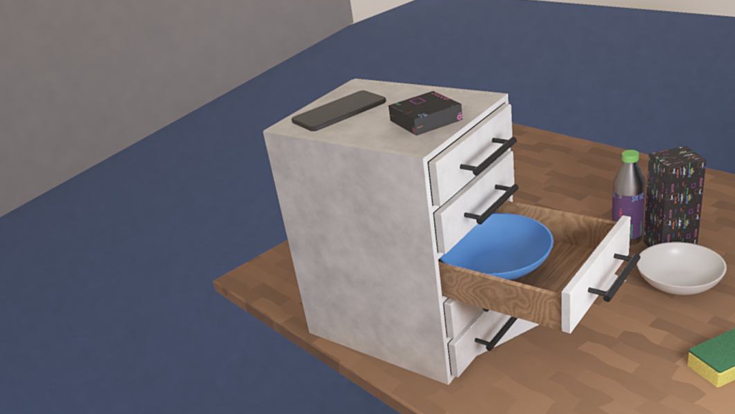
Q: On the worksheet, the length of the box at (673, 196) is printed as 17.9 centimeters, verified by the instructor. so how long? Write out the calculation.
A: True size = 17.9 cm (your figure)
No estimate is needed, so the answer is 17.9 cm.
